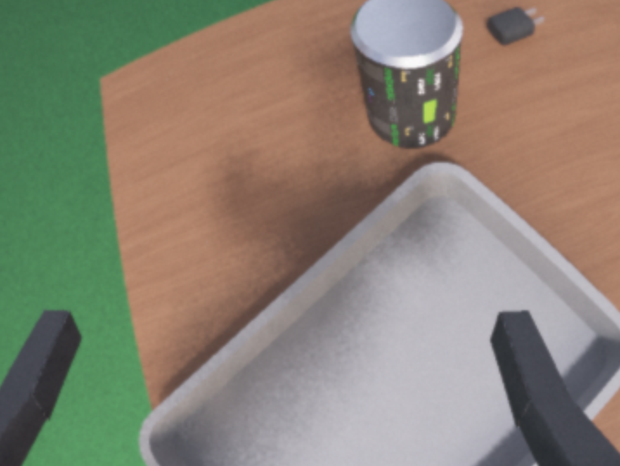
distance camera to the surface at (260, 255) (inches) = 15.2
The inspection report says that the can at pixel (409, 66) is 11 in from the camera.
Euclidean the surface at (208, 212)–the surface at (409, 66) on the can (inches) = 7.6
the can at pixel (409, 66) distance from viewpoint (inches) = 11
